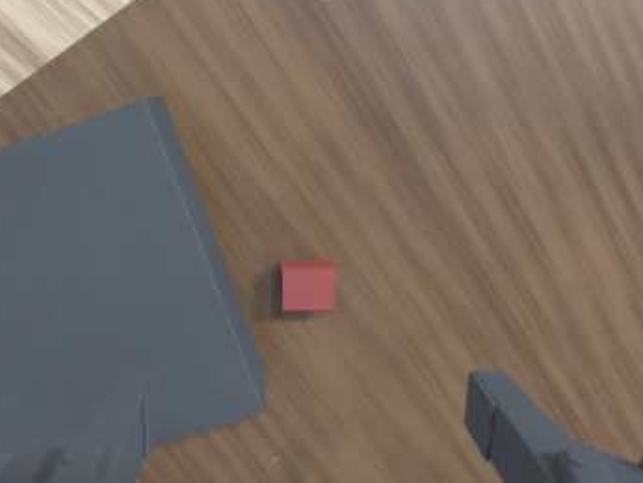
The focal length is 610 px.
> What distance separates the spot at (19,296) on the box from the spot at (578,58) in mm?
~219 mm
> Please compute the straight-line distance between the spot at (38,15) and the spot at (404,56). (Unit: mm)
~133 mm
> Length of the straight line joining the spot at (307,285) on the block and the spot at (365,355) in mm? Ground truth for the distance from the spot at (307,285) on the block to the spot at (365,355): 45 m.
About 45 mm, going by the photo. Is 45 m a typo?
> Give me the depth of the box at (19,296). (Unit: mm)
~208 mm
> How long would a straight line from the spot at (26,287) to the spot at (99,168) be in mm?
~51 mm
